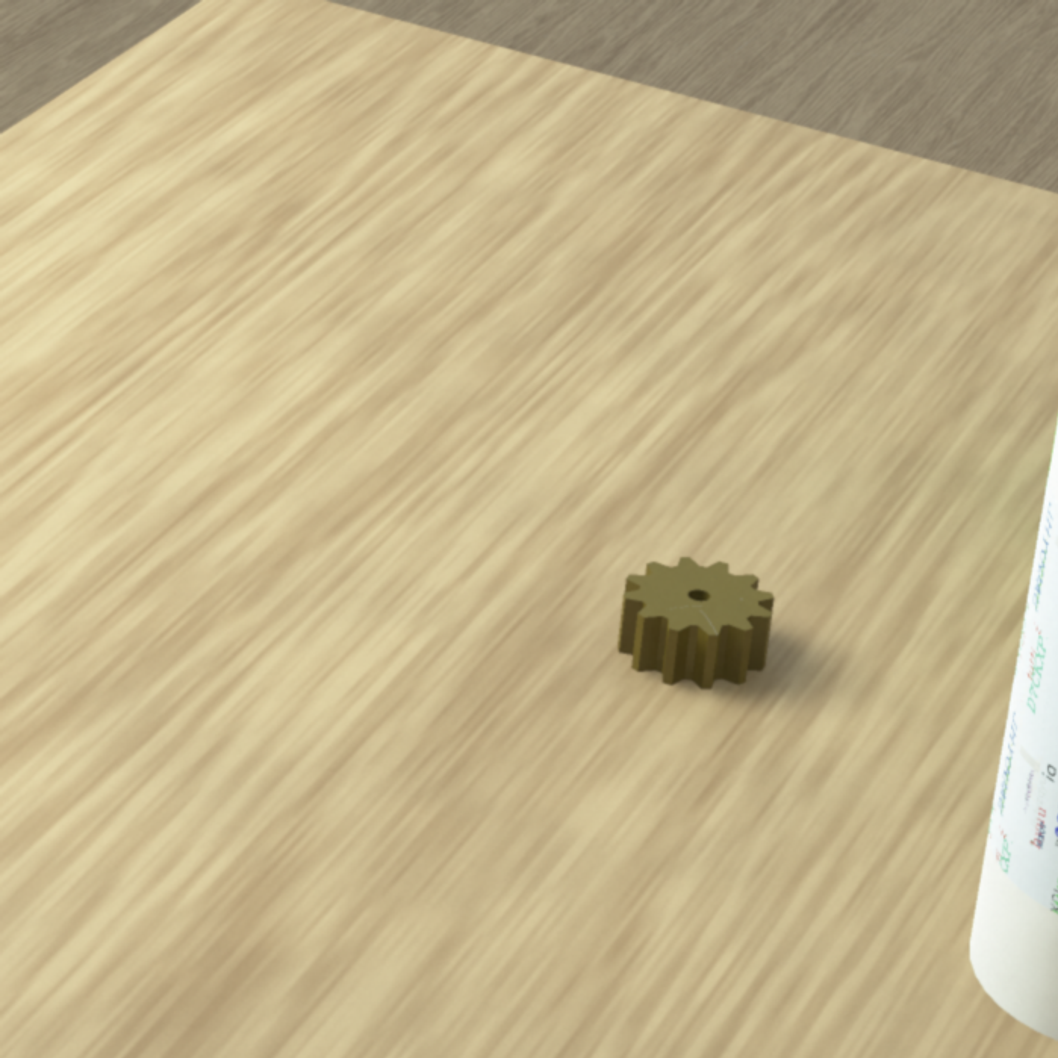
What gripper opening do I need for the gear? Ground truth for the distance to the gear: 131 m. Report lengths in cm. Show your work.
131 m can't be right, so I'll go by the picture.
Distance from the camera ~ 130.8 cm
Opposite edges: (620, 613), (769, 633)
Span in the image = sqrt((769 - 620)**2 + (633 - 613)**2) = 150 px
Focal length ~ 4150 px
Physical span = distance from the camera * span in the image / focal length = 130.8 * 150 / 4150 = 4.7 cm
